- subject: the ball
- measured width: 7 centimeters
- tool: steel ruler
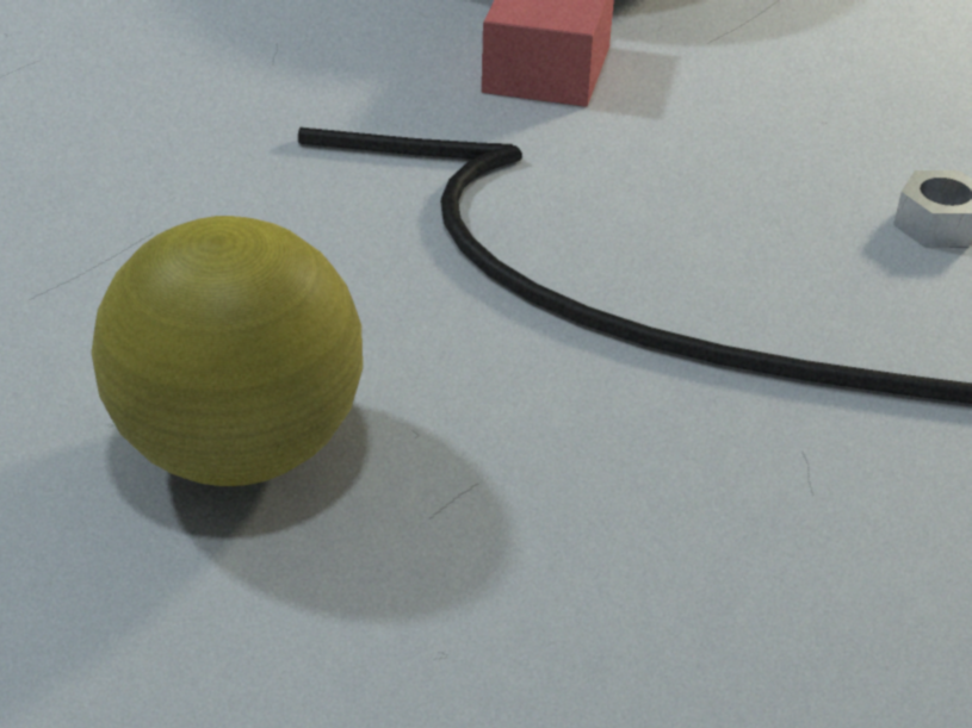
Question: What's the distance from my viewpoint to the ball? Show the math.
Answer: Actual size = 7.0 cm (your figure)
Opposite edges: (132, 445), (323, 255)
Size in the image = √((323 − 132)² + (445 − 255)²) = 269 px
Focal length ≈ 1600 px
Distance from the camera = focal length × actual size / size in the image = 1600 × 7.0 / 269 = 41.6 cm
